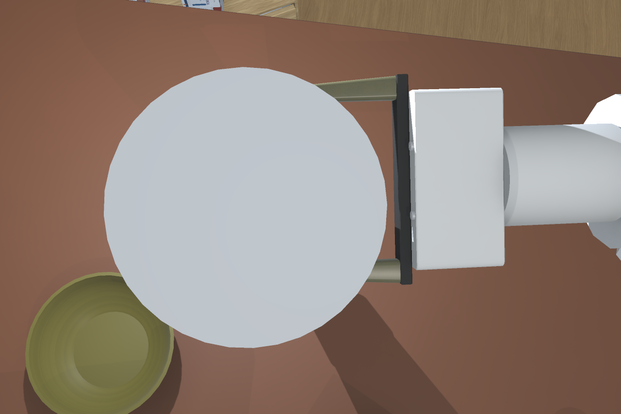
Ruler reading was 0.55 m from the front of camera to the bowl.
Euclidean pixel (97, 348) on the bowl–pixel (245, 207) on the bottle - 0.433 m
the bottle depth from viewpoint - 0.166 m
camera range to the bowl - 0.55 m
